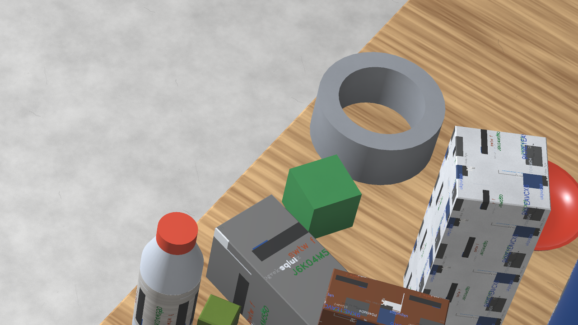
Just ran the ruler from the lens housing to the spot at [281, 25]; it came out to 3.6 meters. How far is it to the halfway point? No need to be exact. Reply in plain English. Going by the figure you gave, it's 1.8 meters.
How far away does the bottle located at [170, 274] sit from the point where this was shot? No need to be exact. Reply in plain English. 1.7 meters.
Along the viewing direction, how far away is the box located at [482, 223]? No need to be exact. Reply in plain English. The camera is 1.7 meters from the box located at [482, 223].
